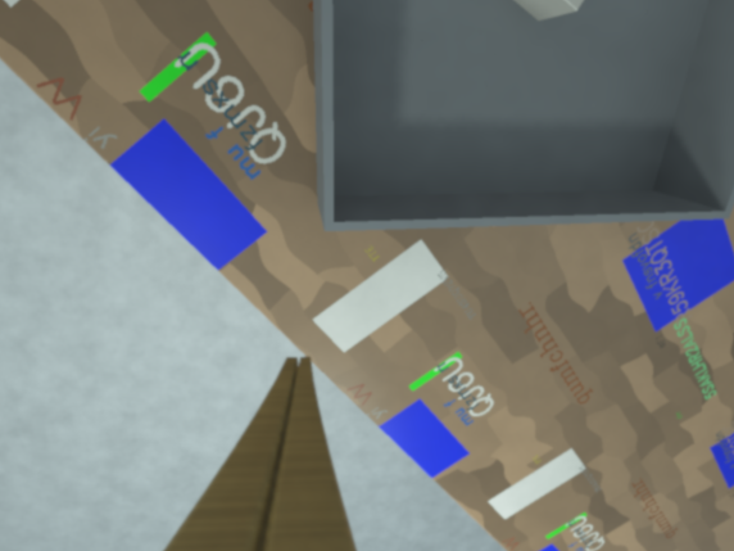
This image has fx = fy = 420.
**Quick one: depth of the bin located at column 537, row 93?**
28.8 cm

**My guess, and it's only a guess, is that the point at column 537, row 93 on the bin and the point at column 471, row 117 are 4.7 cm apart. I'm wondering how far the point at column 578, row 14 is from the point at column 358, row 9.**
14.5 cm

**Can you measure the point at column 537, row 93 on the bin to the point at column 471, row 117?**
4.8 cm

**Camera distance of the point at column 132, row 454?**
114.9 cm

